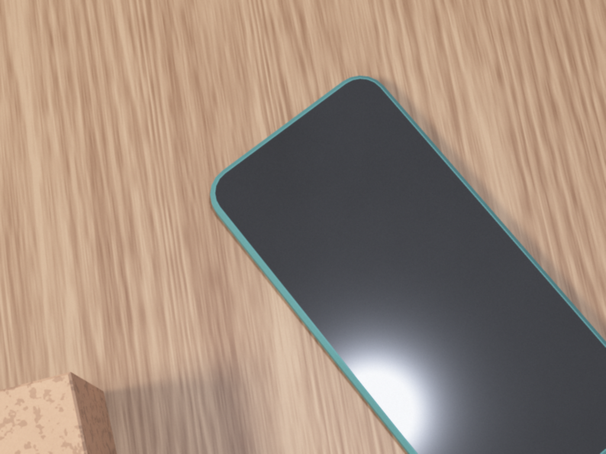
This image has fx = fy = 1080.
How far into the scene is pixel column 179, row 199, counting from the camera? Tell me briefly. 397 mm from the camera.
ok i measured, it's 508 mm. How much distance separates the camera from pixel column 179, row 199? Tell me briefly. 508 mm from the camera.
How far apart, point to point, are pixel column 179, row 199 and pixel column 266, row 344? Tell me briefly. I get 80 mm.
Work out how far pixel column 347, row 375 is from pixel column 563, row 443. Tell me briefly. 97 mm
